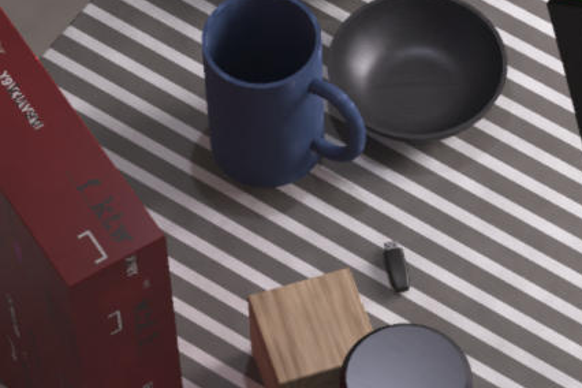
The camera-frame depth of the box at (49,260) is 1.55 metres.
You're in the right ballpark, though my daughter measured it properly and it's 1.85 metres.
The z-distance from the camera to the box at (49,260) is 1.85 metres.
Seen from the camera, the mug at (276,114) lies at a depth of 2.2 metres.
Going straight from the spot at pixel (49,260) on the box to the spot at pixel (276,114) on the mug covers 0.39 metres.
